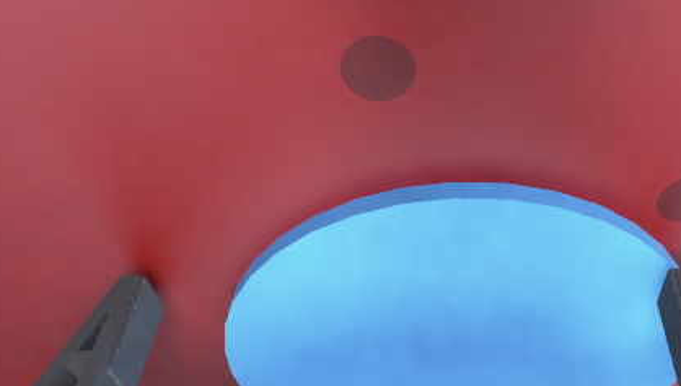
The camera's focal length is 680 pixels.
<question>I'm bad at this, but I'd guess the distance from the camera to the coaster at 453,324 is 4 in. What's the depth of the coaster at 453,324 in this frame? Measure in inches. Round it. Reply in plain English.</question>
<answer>Estimated at 5 in.</answer>
